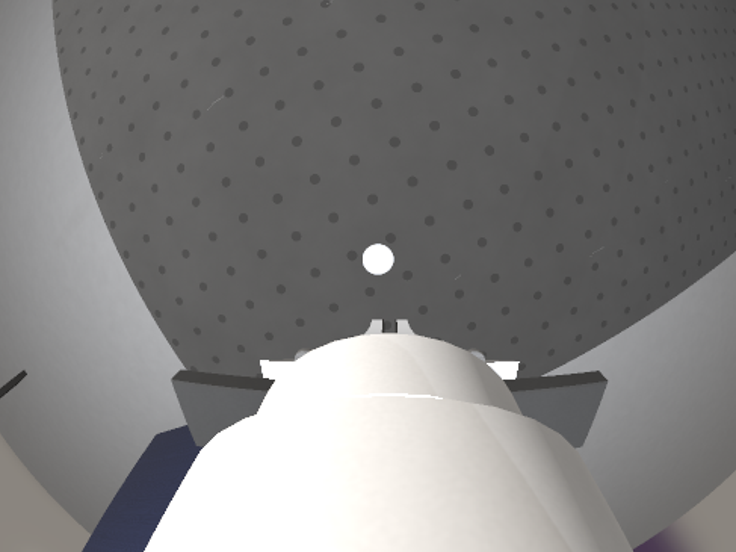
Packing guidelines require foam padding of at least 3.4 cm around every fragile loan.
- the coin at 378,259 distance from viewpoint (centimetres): 26.1
